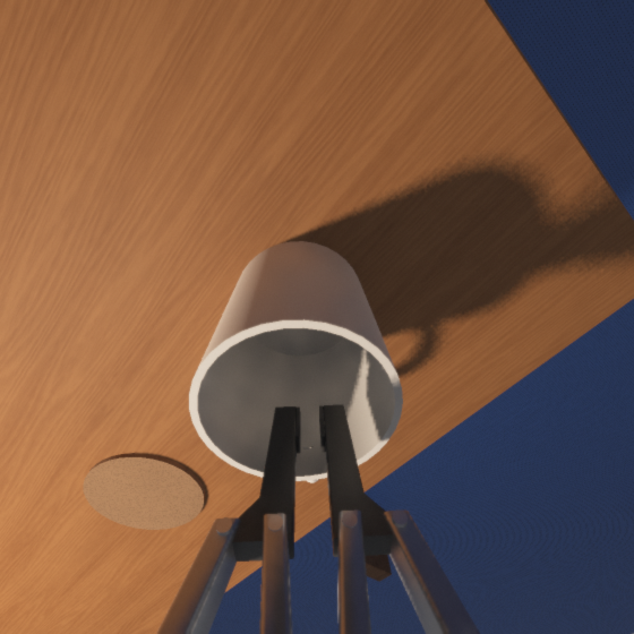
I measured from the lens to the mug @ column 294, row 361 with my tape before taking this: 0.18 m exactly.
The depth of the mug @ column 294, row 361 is 0.18 m.
